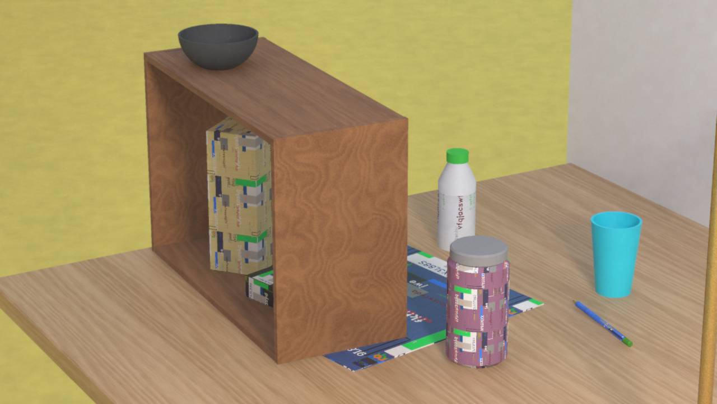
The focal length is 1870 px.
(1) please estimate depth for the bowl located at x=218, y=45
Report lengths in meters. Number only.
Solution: 2.33
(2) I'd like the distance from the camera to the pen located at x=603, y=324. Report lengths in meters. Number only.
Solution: 2.3
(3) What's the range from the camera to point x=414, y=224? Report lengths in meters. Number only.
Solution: 2.64
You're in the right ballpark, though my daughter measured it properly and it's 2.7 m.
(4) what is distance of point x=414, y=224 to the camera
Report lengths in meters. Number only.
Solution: 2.7
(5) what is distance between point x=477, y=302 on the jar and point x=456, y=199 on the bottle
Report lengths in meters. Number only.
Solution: 0.39
